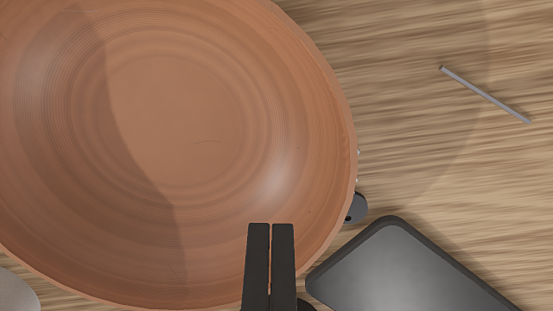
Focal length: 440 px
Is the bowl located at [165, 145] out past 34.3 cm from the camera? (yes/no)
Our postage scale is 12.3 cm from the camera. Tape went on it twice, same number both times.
No
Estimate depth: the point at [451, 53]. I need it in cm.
20.1 cm from the camera.
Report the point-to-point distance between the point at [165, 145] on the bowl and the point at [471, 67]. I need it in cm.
Straight line: 15.4 cm.
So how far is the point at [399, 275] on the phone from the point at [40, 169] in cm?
20.9 cm or so.
